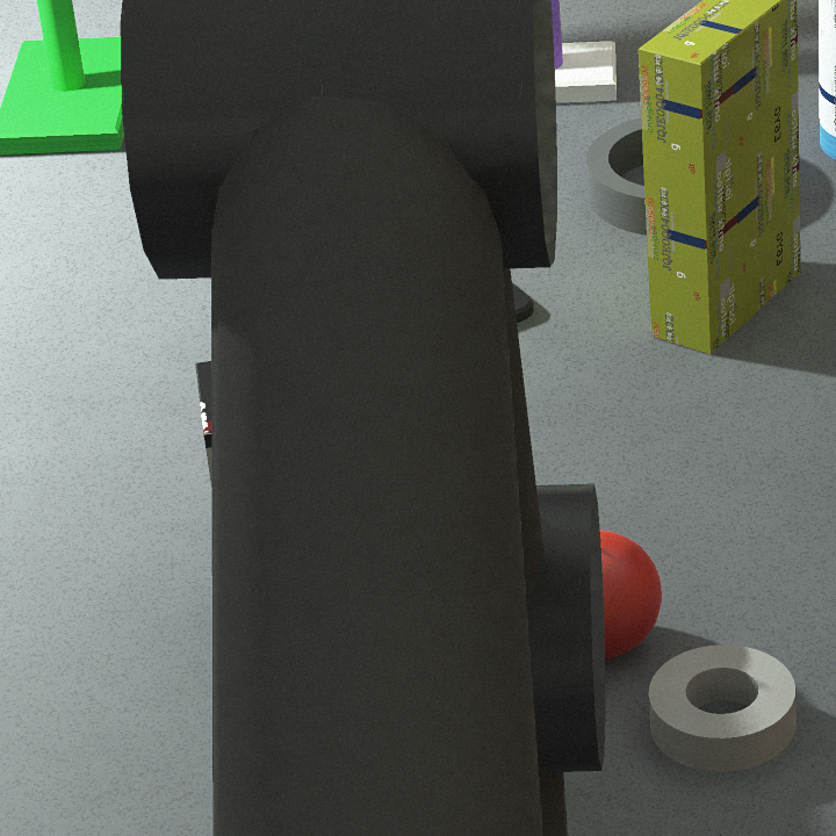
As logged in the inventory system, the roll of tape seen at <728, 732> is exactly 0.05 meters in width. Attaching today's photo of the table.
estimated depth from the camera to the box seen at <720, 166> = 1.2 meters
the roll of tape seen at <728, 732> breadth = 0.05 meters
